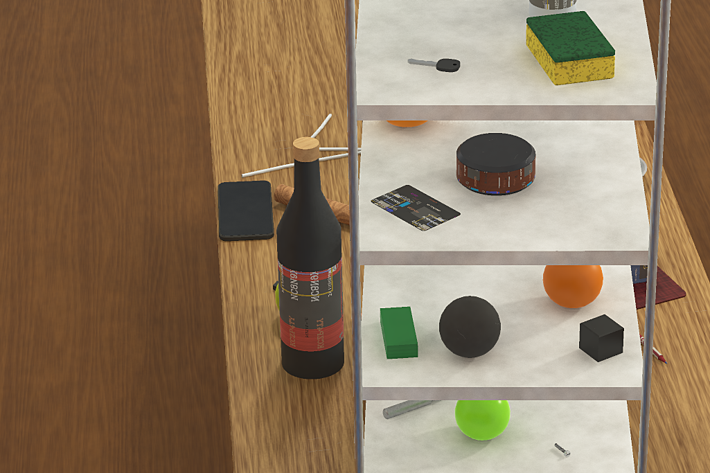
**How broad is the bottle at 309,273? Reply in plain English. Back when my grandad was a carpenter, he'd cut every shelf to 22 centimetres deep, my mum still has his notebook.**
Probably around 7 centimetres.

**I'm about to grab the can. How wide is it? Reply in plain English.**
Approximately 8 centimetres.

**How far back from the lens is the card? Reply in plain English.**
Depth: 256 centimetres.

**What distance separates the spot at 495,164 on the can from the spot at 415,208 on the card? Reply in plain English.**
approx 10 centimetres

